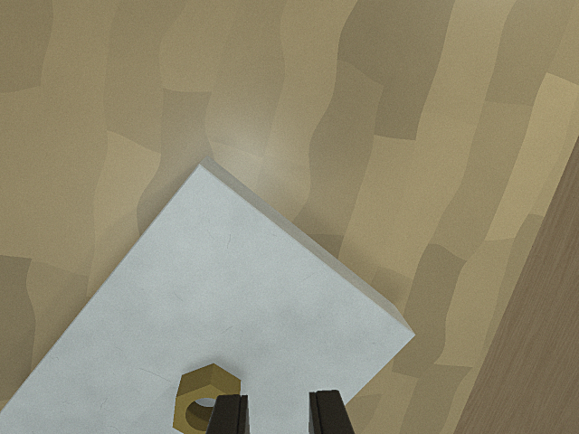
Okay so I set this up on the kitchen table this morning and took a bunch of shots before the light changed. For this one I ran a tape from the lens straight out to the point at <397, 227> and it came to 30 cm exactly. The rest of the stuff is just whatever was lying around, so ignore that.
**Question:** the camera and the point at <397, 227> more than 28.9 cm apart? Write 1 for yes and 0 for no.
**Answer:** 1

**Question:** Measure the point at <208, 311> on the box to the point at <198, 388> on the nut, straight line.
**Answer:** 4.8 cm

